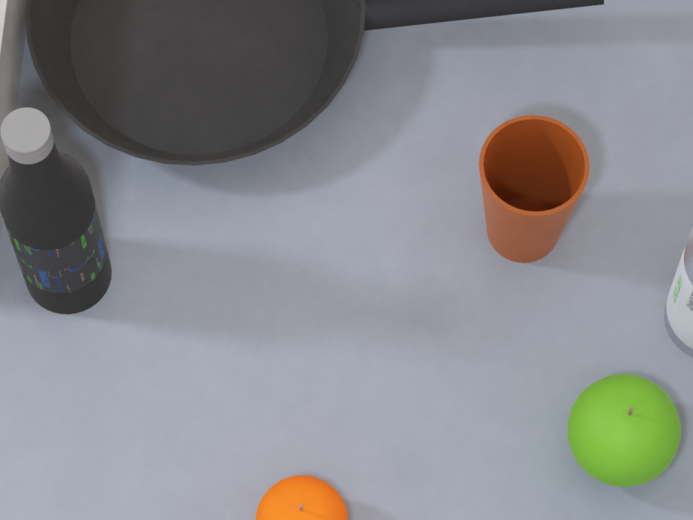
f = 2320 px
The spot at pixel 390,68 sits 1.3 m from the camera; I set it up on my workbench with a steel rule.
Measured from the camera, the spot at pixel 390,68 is 1.3 m away.
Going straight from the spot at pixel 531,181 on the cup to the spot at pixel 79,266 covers 0.25 m.
